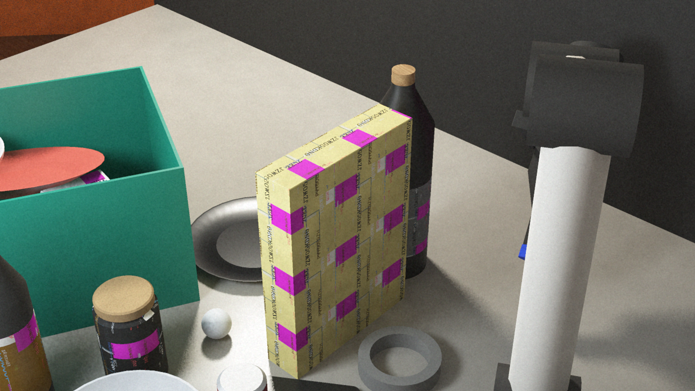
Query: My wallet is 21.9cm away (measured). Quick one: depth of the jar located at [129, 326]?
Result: 105.5cm.
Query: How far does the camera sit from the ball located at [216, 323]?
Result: 117.8cm.
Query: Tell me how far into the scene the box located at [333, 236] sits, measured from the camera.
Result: 107.6cm.
